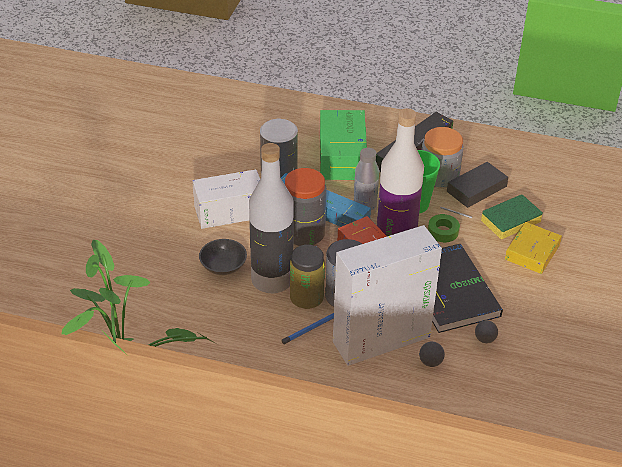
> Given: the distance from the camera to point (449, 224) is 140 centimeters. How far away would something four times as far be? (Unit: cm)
560 centimeters.
